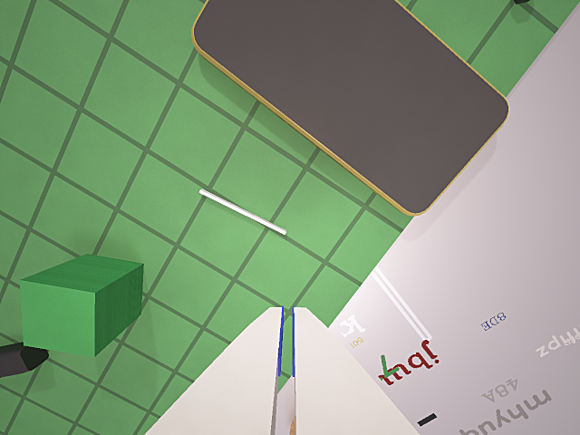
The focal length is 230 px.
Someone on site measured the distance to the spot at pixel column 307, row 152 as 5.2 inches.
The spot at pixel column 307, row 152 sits 5.2 inches from the camera.
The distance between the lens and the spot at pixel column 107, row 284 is 4.7 inches.
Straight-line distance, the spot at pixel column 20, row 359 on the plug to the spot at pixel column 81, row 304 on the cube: 3.6 inches.
